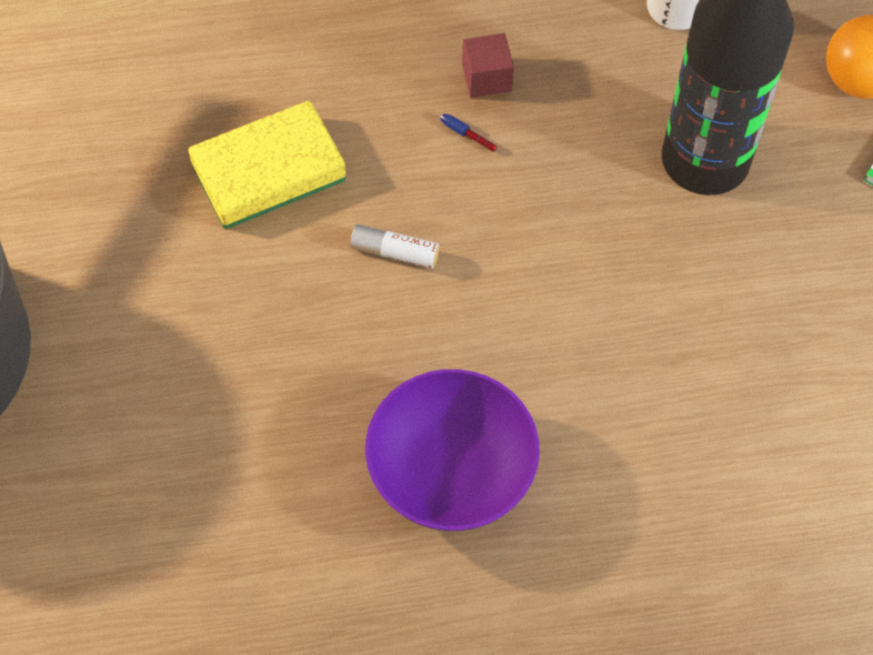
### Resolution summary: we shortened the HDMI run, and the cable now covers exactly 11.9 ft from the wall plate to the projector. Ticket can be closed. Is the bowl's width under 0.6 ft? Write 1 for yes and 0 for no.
1

